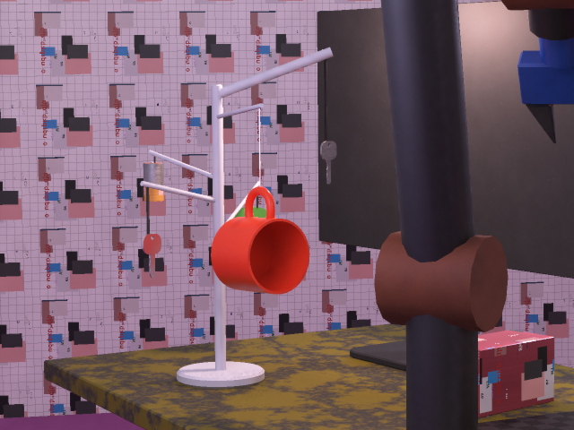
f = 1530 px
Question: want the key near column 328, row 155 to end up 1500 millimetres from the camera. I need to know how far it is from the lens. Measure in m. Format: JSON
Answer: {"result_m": 1.94}

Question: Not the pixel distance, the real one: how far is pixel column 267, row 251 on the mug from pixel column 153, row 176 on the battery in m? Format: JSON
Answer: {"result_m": 0.24}

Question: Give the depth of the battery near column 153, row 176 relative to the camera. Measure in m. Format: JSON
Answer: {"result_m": 2}

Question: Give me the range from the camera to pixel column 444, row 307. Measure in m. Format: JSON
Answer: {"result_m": 1.41}

